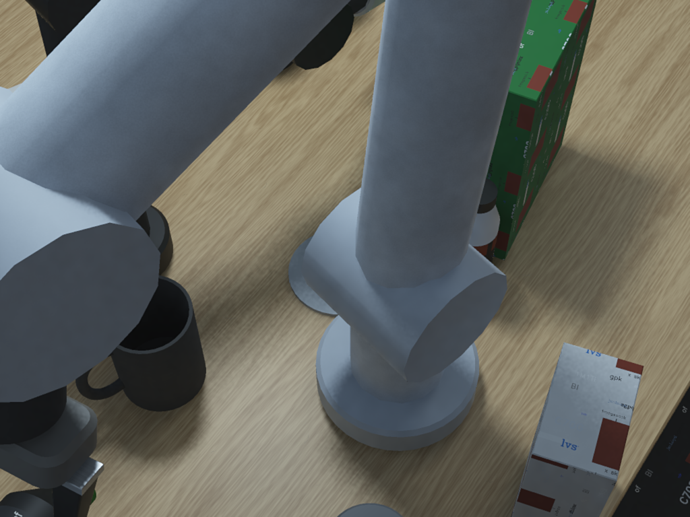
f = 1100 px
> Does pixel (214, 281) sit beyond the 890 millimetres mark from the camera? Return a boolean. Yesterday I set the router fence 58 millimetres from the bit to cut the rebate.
True.
